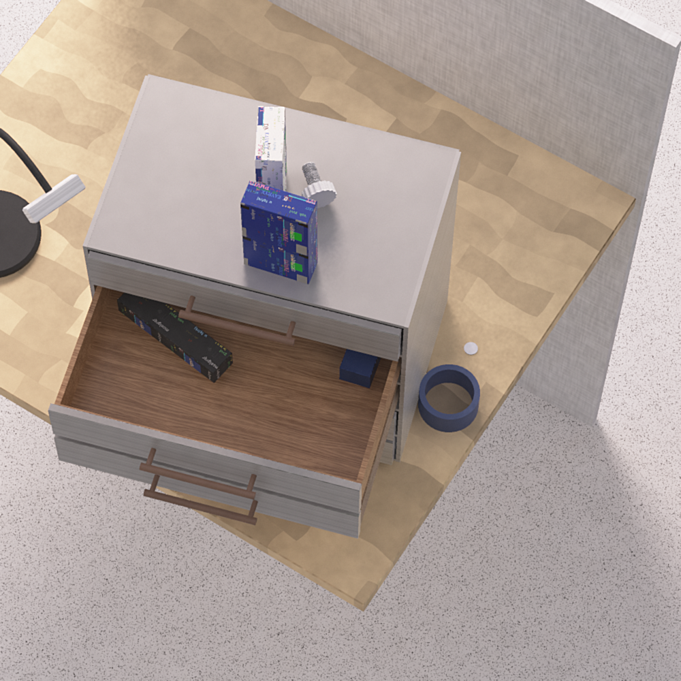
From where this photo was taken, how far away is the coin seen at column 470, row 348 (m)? Roughly 4.05 m.
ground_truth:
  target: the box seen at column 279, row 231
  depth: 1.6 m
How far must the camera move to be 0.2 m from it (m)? That comes to 1.4 m.
